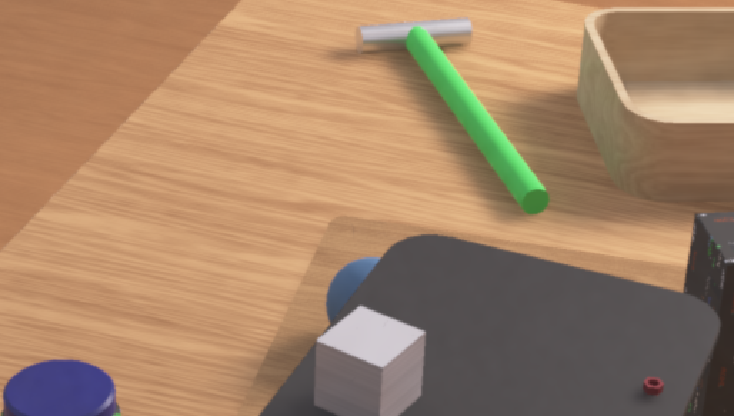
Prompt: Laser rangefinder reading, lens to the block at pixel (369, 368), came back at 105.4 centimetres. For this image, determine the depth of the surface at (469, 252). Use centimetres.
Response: 124.7

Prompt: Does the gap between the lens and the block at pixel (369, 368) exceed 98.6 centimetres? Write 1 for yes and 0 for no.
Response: 1

